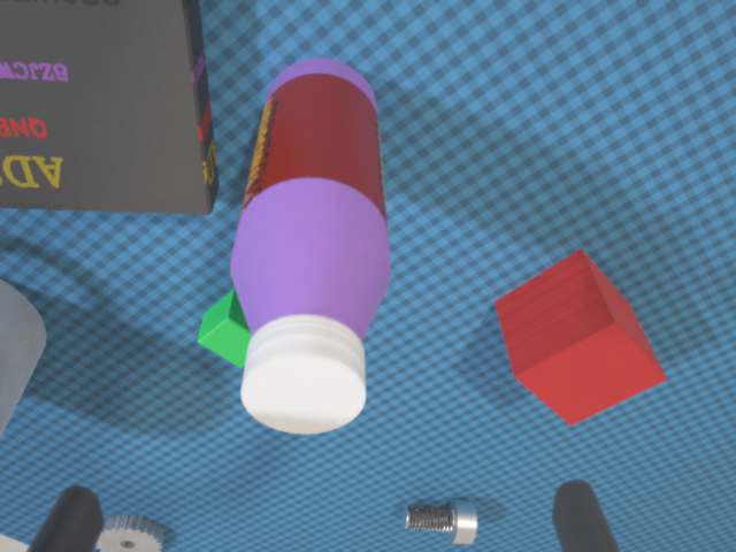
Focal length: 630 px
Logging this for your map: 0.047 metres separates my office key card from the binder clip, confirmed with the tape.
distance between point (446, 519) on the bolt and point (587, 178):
0.277 metres
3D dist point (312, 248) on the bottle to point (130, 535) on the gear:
0.399 metres
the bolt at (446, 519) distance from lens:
0.455 metres
